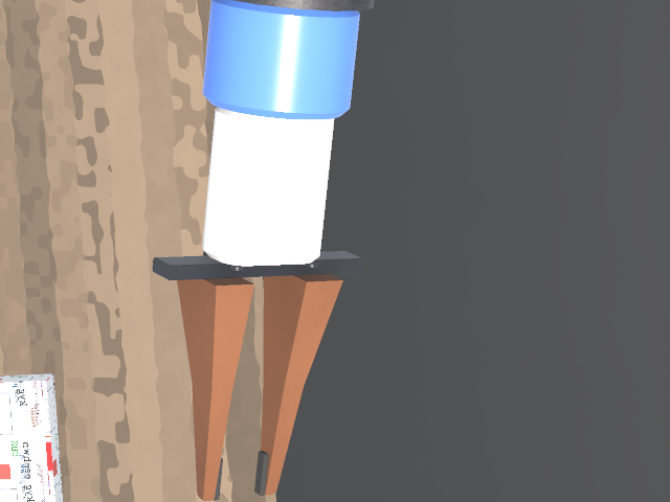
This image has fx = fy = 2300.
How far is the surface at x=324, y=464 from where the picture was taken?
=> Measured from the camera, the surface at x=324, y=464 is 1043 millimetres away.
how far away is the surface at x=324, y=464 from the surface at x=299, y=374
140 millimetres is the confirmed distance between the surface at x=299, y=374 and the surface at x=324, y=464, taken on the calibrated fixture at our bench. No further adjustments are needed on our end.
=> The 3D distance between the surface at x=299, y=374 and the surface at x=324, y=464 comes to 140 millimetres.
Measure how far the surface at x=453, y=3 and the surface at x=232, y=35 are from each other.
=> Measured point to point, the surface at x=453, y=3 and the surface at x=232, y=35 are 149 millimetres apart.
